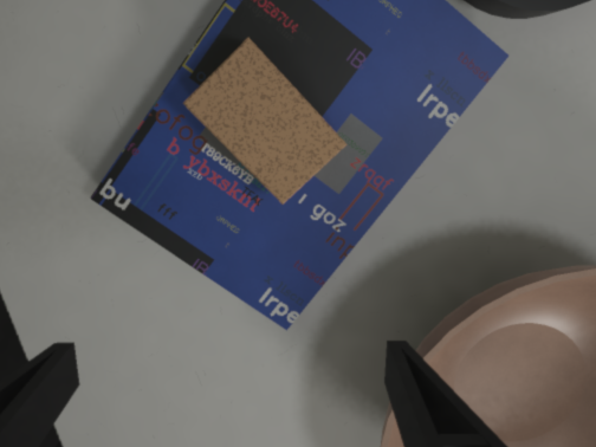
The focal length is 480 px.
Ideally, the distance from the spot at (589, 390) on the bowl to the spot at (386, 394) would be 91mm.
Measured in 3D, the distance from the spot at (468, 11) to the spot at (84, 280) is 246mm.
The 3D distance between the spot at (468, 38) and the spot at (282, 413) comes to 230mm.
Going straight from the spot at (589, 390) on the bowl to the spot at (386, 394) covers 121mm.
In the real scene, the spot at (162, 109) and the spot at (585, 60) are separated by 214mm, point to point.
